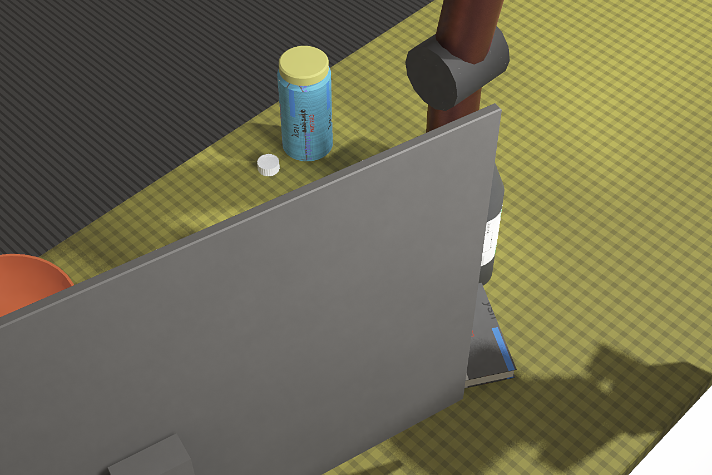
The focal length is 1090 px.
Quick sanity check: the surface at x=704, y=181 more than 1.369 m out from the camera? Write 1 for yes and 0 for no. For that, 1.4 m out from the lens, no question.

1

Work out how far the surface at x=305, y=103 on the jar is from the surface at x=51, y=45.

1.938 m

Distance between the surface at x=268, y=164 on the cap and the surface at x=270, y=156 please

0.016 m

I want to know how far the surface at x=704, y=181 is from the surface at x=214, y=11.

2.045 m

